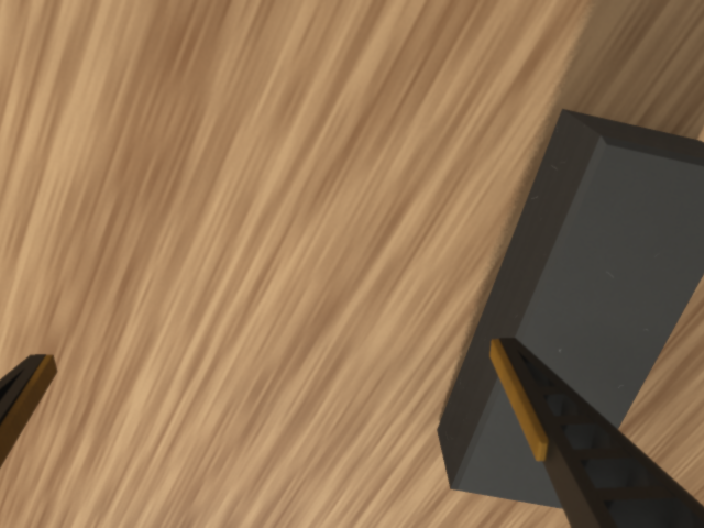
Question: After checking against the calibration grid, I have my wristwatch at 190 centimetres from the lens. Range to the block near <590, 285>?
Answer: 14 centimetres

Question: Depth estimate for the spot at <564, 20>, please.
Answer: 14 centimetres

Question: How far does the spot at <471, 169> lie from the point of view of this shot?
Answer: 15 centimetres

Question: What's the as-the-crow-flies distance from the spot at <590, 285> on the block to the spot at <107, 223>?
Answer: 11 centimetres

